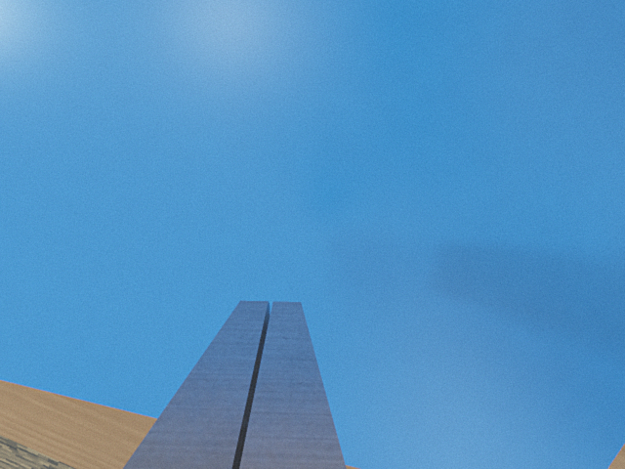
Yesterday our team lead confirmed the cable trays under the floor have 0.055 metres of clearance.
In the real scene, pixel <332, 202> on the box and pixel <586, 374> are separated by 0.092 metres, point to point.
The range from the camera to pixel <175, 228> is 0.136 metres.
